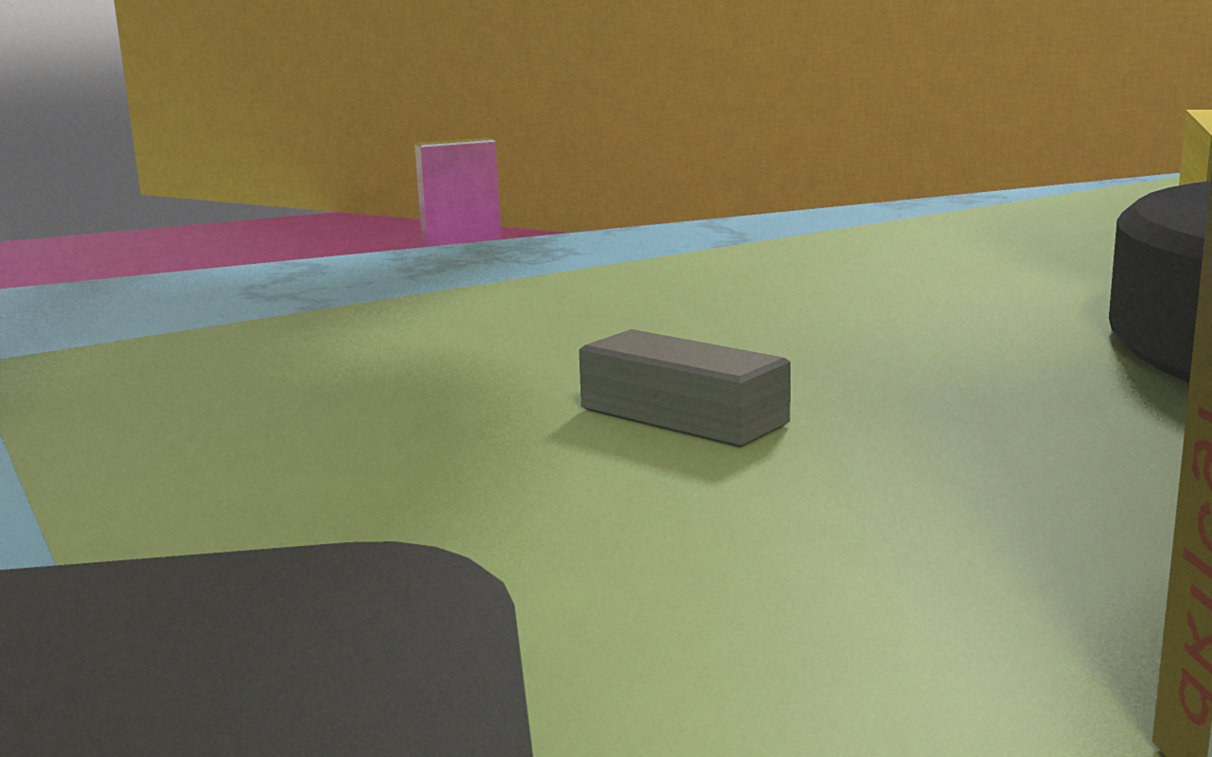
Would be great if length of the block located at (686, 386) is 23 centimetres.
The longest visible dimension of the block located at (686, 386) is 4.9 centimetres.
